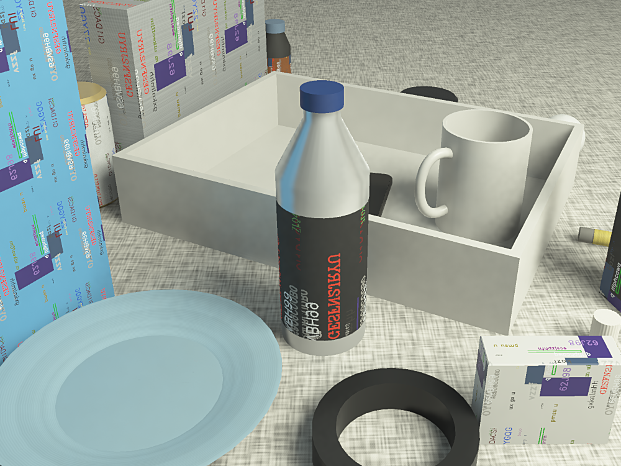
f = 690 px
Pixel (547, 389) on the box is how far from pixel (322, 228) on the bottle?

That's roughly 18 cm.

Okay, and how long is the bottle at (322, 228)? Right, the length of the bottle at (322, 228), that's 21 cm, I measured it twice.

21 cm.

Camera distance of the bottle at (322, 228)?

The depth is 47.8 cm.

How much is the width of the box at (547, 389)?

9.2 cm wide.

